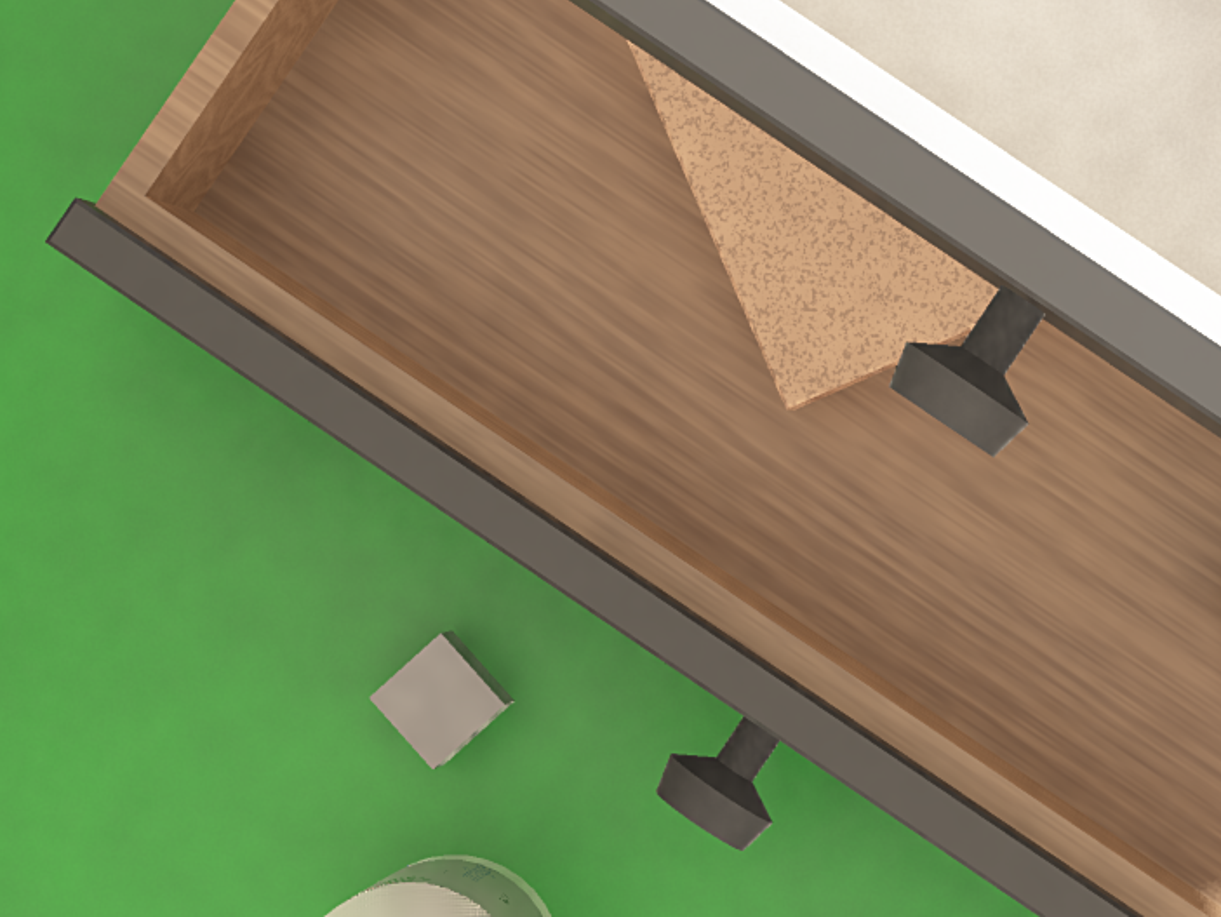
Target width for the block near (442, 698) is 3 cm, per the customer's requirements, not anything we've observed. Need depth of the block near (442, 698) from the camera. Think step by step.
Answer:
Actual size ≈ 2.5 cm
Endpoints: (402, 735), (480, 664)
Size in the image = √((480 − 402)² + (735 − 664)²) = 105 px
Focal length ≈ 5090 px
Distance = focal length × actual size / size in the image = 5090 × 2.5 / 105 = 121.2 cm
